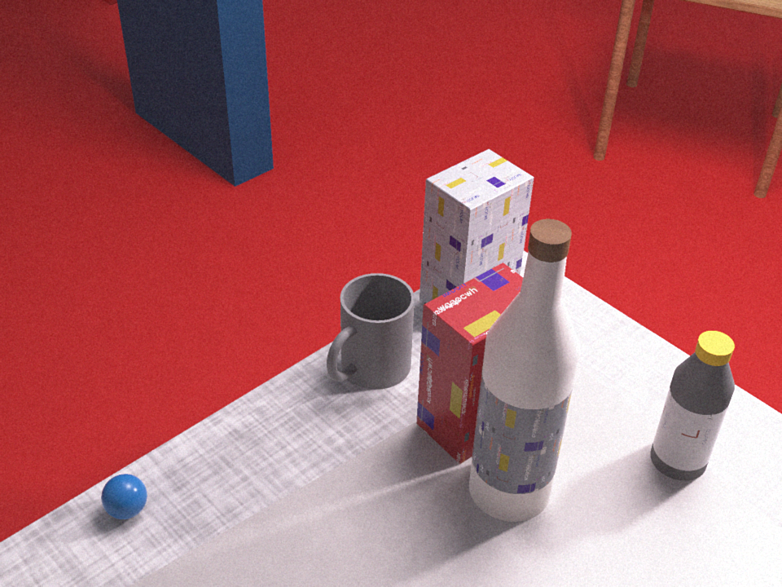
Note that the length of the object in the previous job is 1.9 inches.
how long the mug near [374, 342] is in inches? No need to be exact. 5 inches
